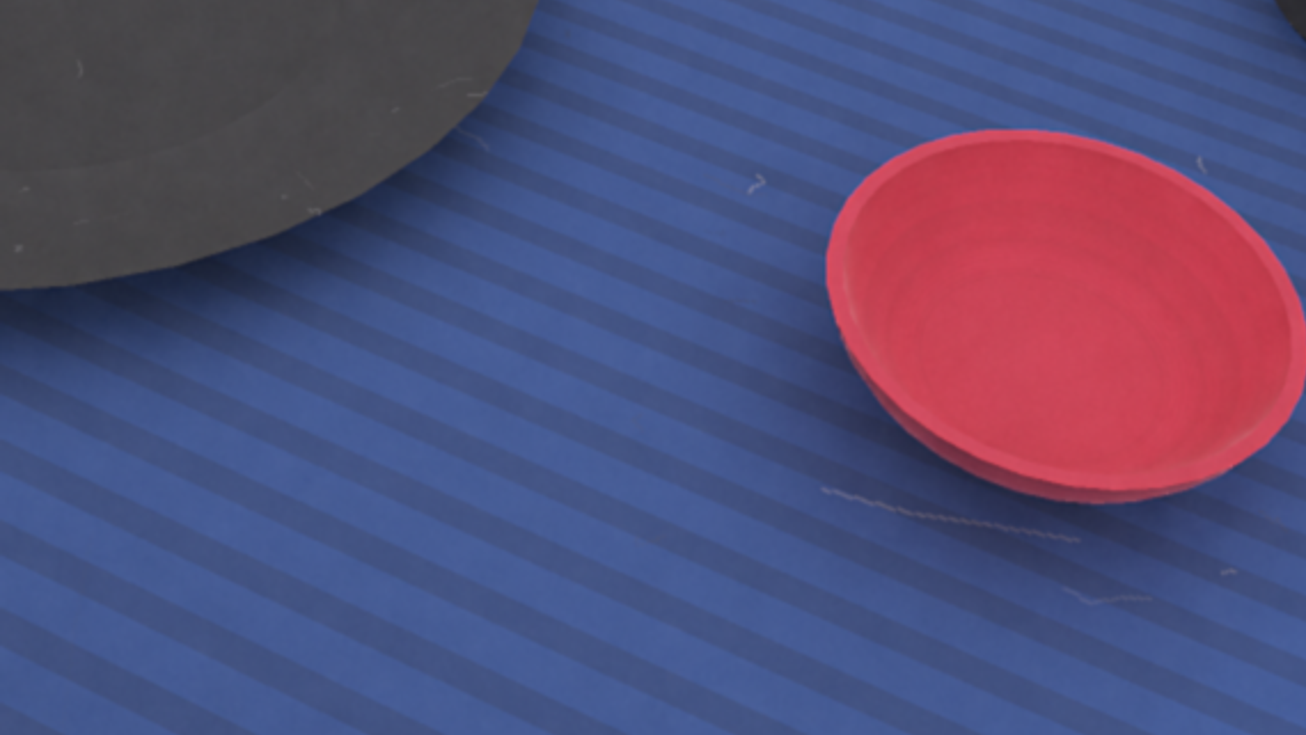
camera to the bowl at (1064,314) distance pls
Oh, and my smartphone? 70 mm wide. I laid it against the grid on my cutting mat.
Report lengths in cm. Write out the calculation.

Actual size ≈ 8.8 cm
Opposite edges: (832, 241), (1297, 395)
Apparent size = √((1297 - 832)² + (395 - 241)²) = 490 px
Focal length ≈ 1700 px
Distance from the camera = focal length × actual size / apparent size = 1700 × 8.8 / 490 = 30.5 cm
